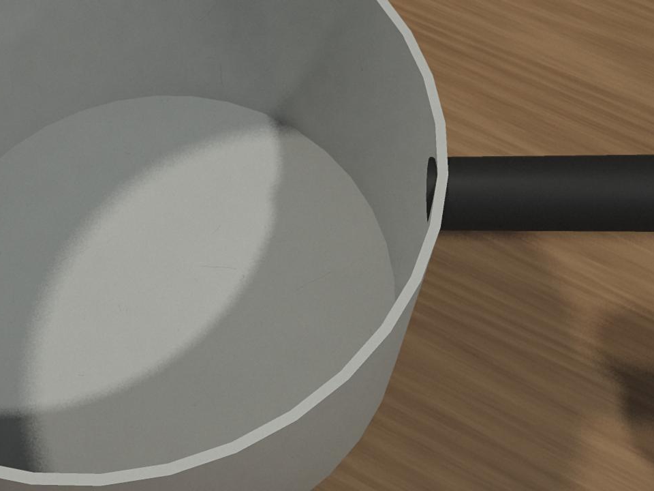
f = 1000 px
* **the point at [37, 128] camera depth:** 42.2 centimetres
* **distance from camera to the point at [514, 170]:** 28.8 centimetres
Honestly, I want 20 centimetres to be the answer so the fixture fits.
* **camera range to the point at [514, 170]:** 28.8 centimetres
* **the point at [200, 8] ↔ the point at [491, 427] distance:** 19.2 centimetres
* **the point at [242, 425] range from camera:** 37 centimetres
